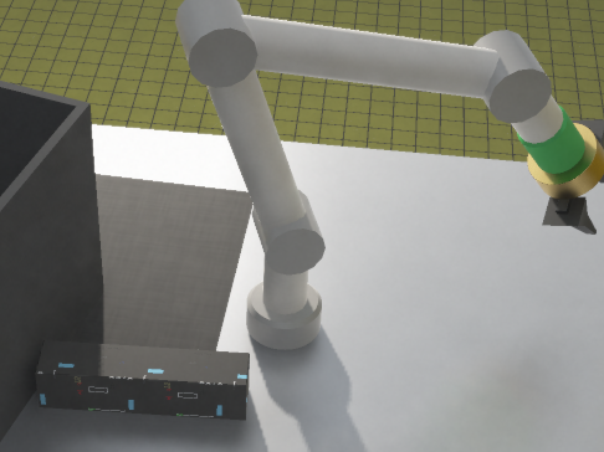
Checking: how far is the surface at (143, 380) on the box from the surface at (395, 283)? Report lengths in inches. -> approx. 11.5 inches
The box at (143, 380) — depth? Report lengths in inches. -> approx. 44.8 inches
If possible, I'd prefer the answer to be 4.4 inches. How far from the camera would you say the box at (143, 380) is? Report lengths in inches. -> approx. 44.8 inches
